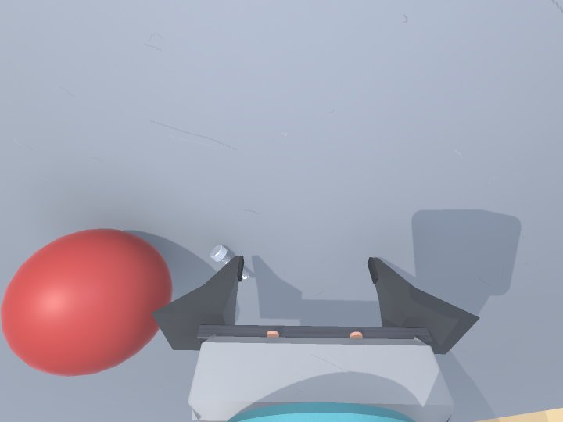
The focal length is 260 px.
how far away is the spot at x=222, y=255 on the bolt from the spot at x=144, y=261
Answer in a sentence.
My estimate is 42 mm.
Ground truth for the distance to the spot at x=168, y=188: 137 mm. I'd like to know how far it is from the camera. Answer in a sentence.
No need to estimate: it's 137 mm.
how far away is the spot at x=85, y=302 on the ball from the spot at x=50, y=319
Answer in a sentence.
I get 13 mm.
